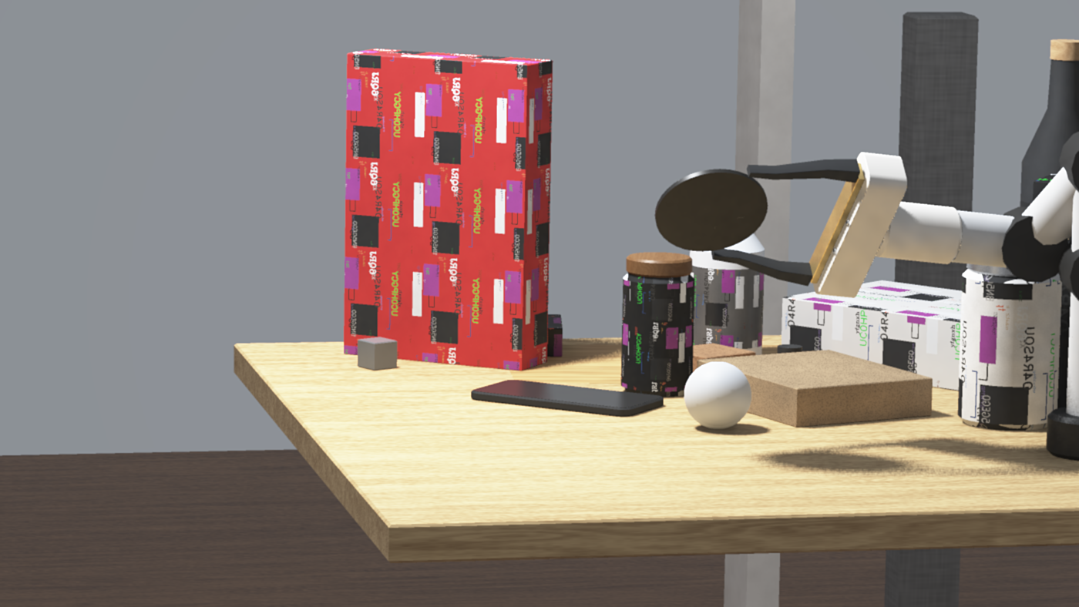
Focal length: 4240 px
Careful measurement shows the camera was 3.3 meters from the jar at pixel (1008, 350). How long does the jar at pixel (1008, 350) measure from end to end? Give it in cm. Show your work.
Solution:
Distance = 330.0 cm (as stated)
Edge pixels: (1006, 430), (1012, 274)
Span in pixels = sqrt((1012 - 1006)**2 + (430 - 274)**2) = 156 px
Real span = distance * span in pixels / focal length = 330.0 * 156 / 4240 = 12.1 cm
